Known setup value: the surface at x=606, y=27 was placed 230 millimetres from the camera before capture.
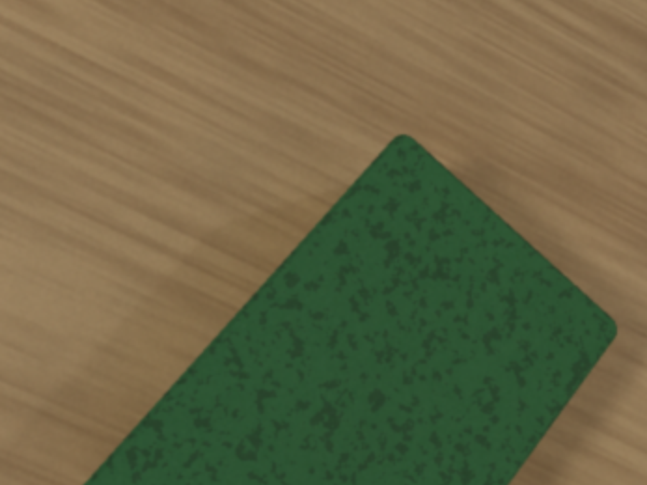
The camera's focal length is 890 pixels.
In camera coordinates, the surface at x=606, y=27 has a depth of 230 millimetres.
